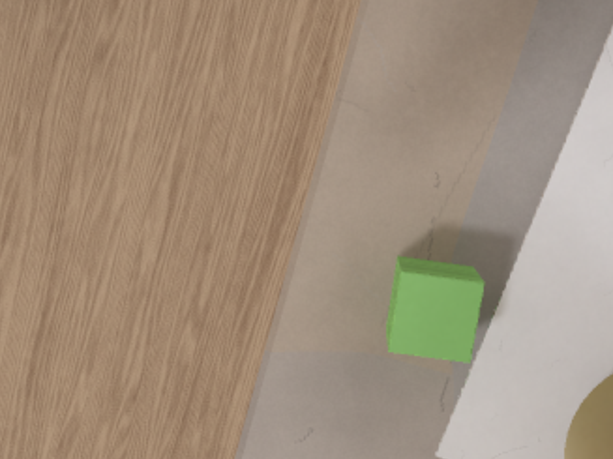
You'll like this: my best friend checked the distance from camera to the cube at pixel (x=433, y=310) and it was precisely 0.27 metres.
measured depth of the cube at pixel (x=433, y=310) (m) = 0.27
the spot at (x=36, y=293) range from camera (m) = 1.56
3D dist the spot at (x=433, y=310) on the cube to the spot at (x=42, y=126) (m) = 1.36
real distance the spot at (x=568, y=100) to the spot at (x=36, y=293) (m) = 1.42
